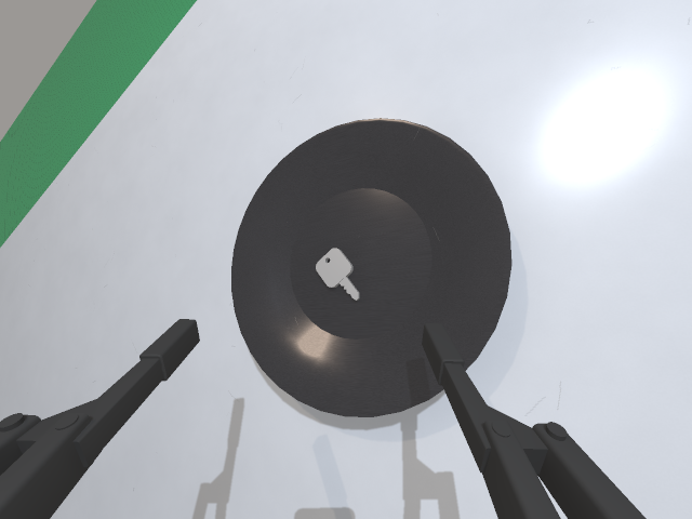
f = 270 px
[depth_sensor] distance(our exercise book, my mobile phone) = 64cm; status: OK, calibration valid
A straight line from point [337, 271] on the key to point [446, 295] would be 7cm long.
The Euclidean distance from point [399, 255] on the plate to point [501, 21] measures 18cm.
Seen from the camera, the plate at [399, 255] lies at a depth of 18cm.
